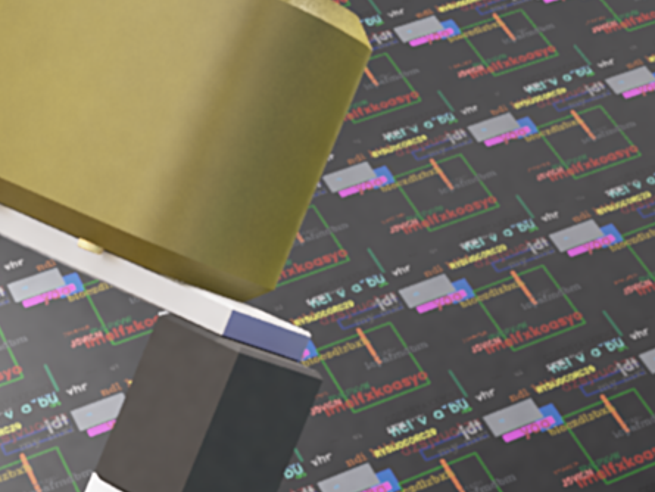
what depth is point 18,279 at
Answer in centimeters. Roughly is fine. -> 183 cm
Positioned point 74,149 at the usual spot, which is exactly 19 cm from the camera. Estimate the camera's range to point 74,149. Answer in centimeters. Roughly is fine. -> 19 cm
